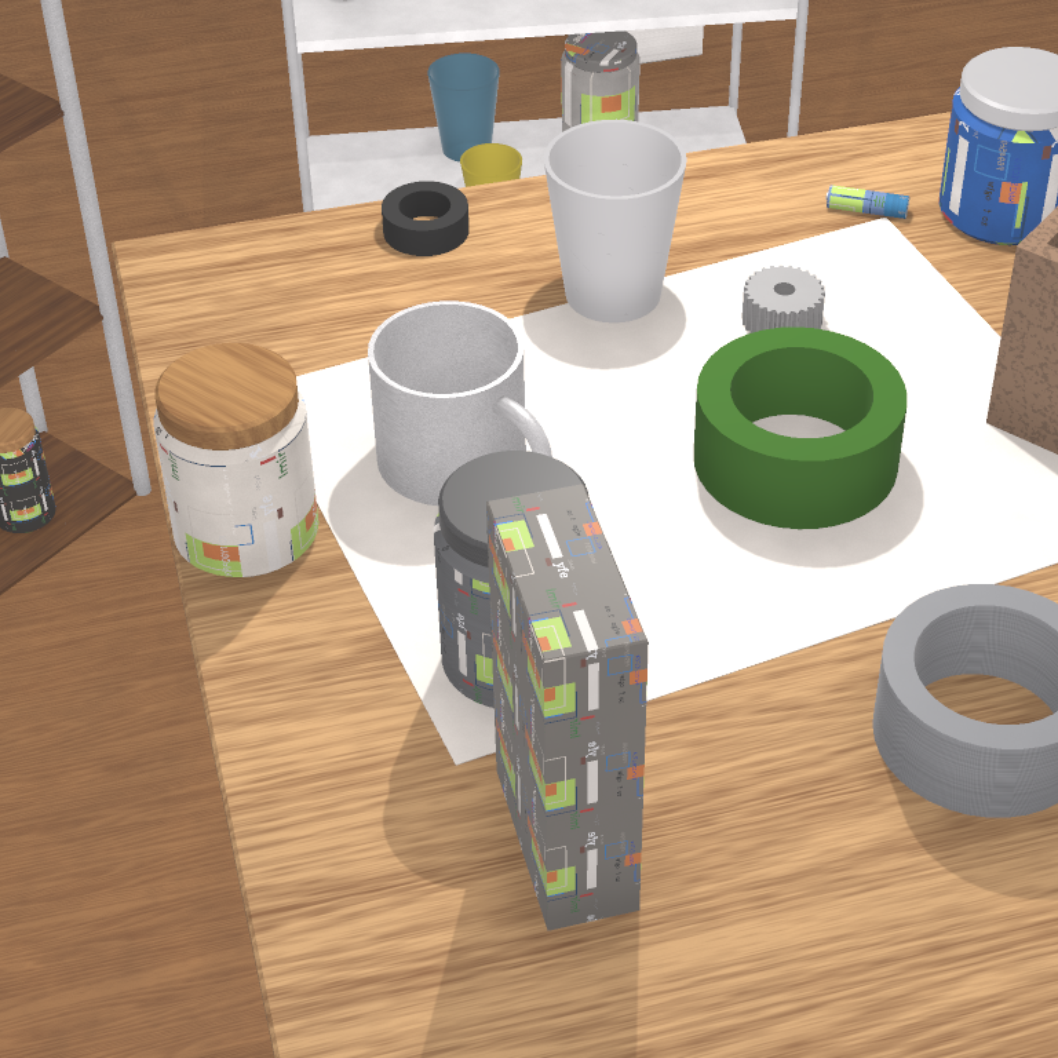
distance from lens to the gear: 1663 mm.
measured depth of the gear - 1663 mm
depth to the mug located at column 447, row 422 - 1479 mm
